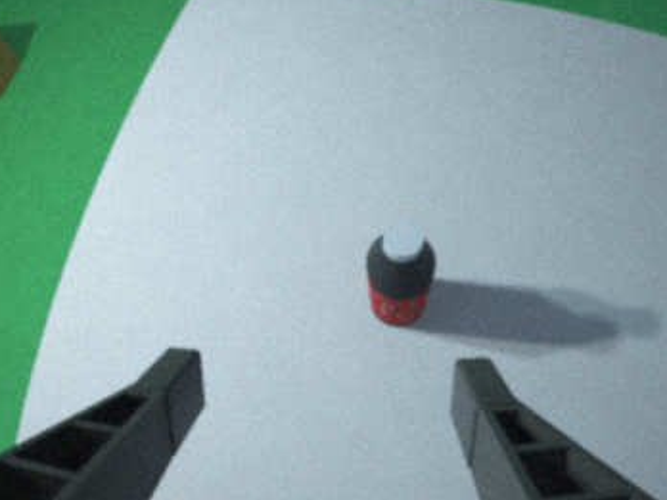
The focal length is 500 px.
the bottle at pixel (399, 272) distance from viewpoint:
0.389 m.
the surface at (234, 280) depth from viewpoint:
0.561 m.
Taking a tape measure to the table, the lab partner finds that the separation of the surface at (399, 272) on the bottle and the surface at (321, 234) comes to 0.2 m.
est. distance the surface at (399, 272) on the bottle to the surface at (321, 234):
0.2 m.
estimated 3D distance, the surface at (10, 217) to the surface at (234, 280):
1.556 m.
